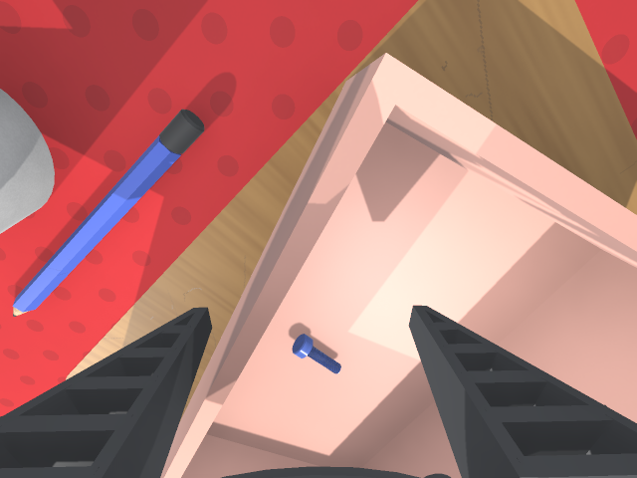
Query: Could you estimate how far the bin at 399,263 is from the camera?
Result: About 13.2 cm from the camera.
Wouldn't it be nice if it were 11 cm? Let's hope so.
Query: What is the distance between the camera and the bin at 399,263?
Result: I'd estimate 13.2 cm.
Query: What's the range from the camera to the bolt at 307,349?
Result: Approximately 14.4 cm.
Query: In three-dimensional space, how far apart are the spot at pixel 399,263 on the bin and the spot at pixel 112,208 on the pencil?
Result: Around 12.6 cm, point to point.
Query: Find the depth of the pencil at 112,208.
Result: 11.5 cm.
